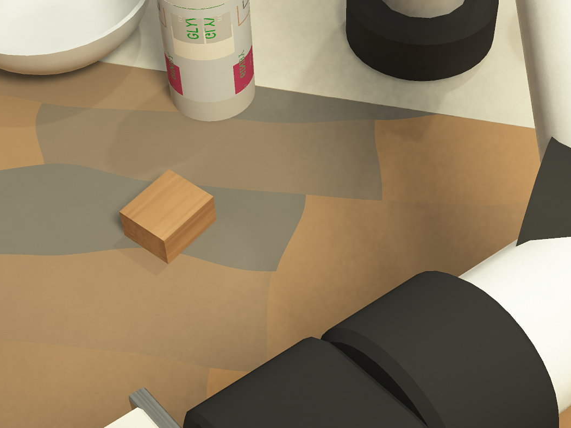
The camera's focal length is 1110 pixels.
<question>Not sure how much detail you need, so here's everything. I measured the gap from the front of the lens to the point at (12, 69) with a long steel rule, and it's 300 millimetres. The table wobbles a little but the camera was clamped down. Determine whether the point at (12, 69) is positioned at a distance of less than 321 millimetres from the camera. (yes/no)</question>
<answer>Yes</answer>
